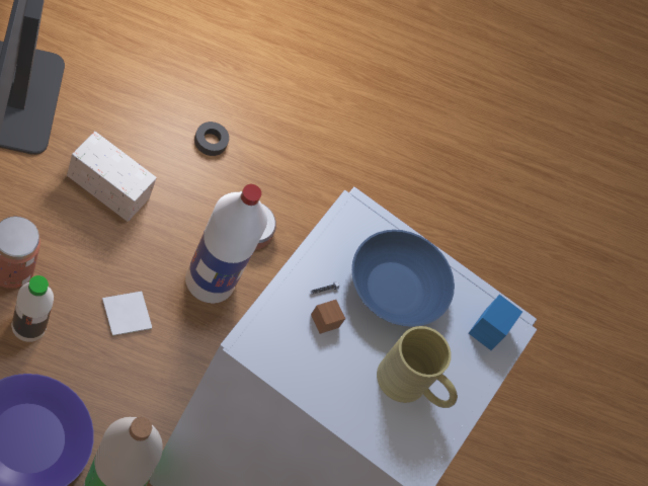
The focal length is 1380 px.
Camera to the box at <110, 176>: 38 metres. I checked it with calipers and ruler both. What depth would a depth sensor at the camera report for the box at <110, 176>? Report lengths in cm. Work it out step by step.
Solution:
38 metres can't be right, so I'll go by the picture.
True size ≈ 9.2 cm
Edge pixels: (95, 196), (126, 155)
Apparent size = √((126 − 95)² + (196 − 155)²) = 51 px
Distance from the camera = focal length × true size / apparent size = 1380 × 9.2 / 51 = 248.9 cm
